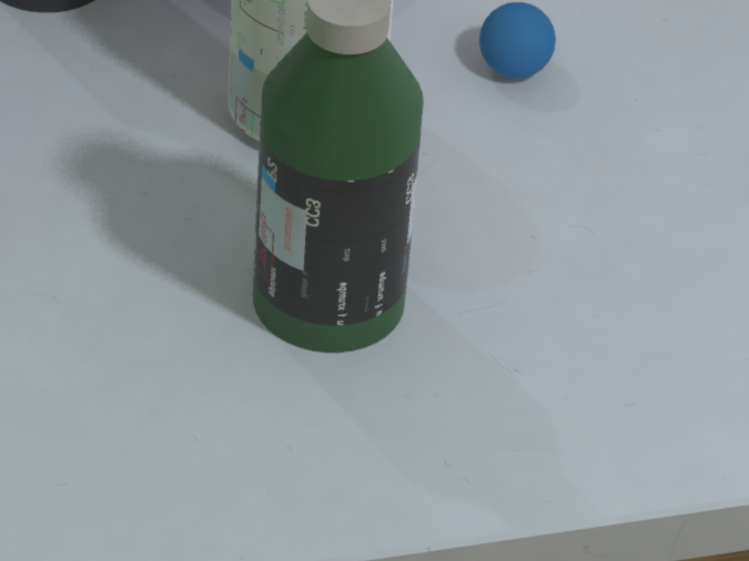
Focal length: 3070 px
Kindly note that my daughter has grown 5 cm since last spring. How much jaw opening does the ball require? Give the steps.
Distance ≈ 129.1 cm
Edge pixels: (479, 40), (555, 40)
Size in pixels = 555 - 479 = 76 px
True size = distance × size in pixels / focal length = 129.1 × 76 / 3070 = 3.2 cm
